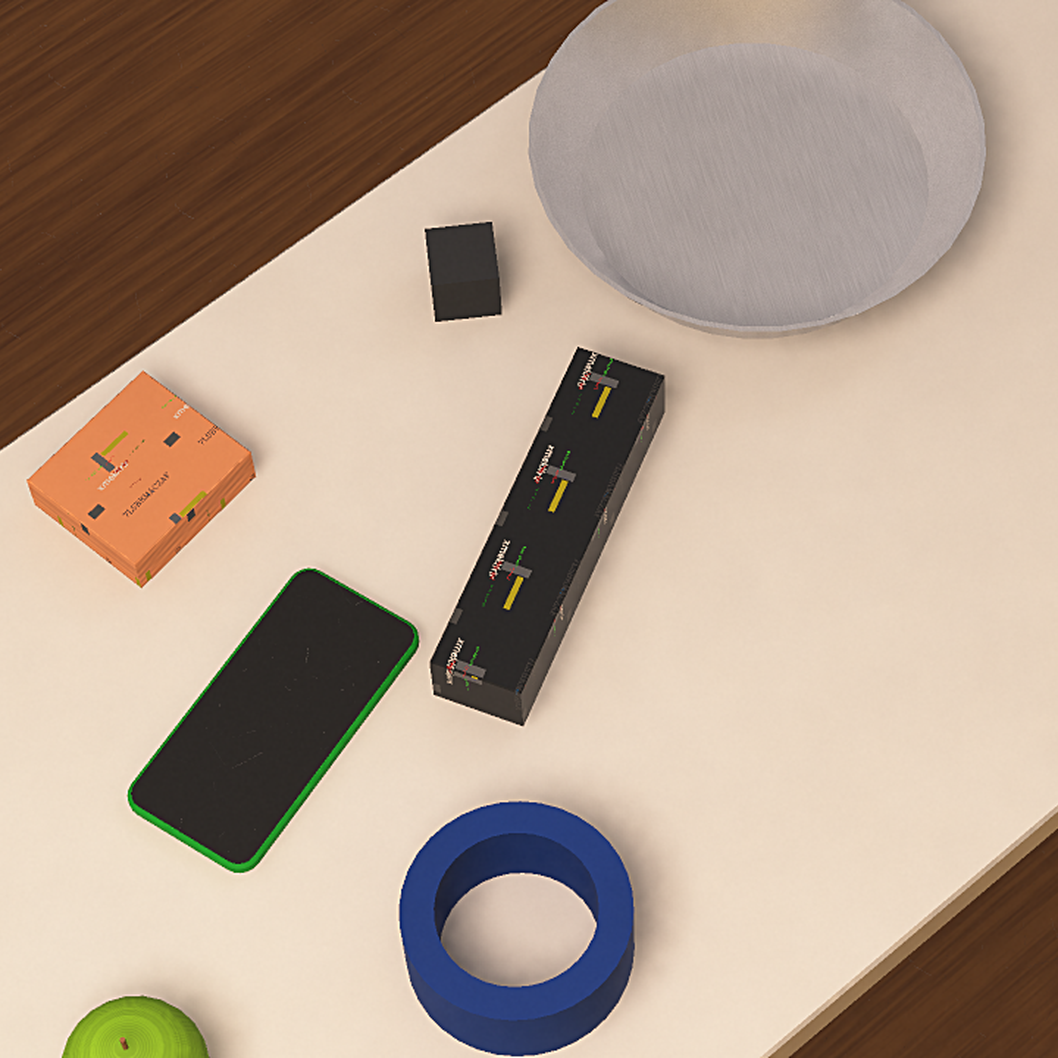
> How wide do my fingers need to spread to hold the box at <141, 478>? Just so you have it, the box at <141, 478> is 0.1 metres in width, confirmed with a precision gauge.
0.1 metres.
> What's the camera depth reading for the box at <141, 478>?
Roughly 1.88 metres.
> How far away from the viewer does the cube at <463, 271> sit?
Roughly 1.93 metres.
